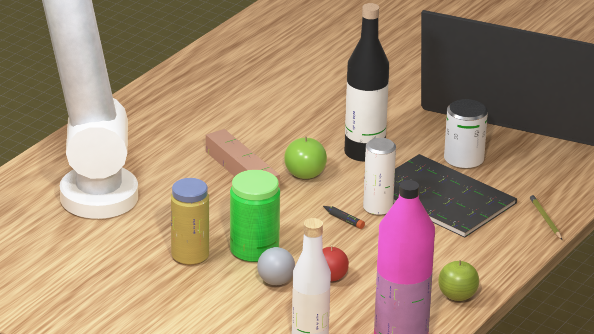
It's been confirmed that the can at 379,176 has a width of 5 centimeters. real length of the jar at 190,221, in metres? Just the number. 0.15
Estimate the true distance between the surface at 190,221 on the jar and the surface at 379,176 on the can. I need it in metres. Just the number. 0.36
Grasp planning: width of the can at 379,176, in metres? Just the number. 0.05
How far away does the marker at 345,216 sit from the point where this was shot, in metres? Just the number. 3.75
